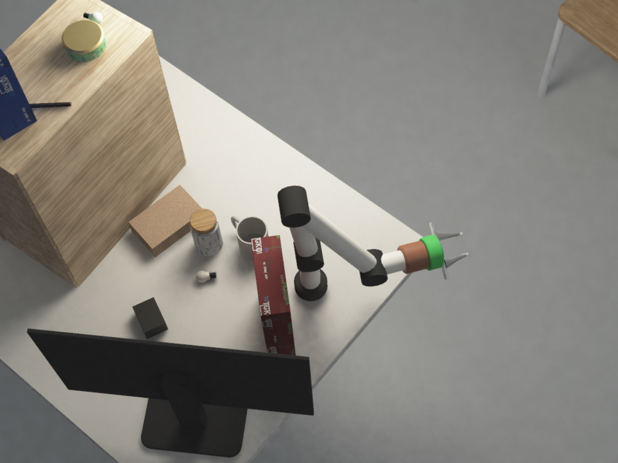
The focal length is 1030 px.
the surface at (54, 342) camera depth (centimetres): 194
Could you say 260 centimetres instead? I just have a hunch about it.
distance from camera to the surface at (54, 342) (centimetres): 194
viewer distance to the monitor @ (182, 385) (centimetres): 200
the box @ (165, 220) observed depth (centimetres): 244
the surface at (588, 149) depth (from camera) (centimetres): 362
